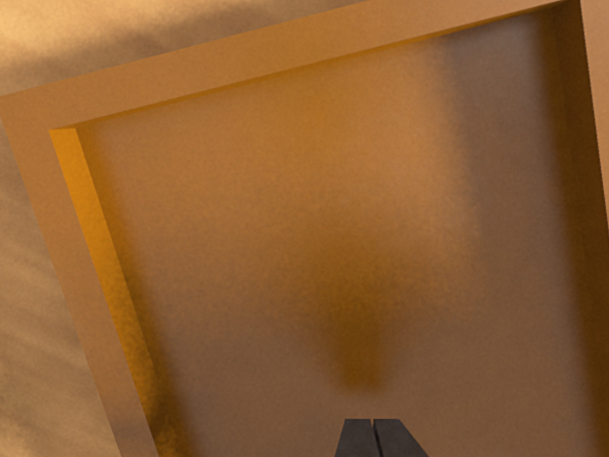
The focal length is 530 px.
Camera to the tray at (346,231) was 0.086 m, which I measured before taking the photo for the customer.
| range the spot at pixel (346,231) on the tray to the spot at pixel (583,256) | 0.039 m |
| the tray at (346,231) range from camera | 0.086 m |
